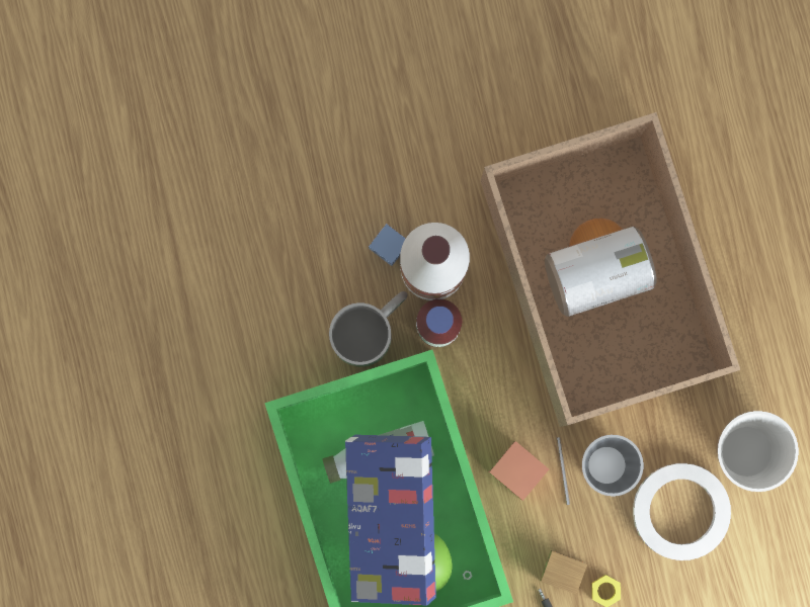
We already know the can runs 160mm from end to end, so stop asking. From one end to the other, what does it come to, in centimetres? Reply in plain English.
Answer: The true length of the can, not its pixel size, is 16 cm.
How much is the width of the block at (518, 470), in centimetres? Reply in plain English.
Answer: Width-wise, the block at (518, 470) comes in at 7 cm.
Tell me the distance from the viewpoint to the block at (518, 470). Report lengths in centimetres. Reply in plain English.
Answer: The block at (518, 470) sits 458 cm from the camera.
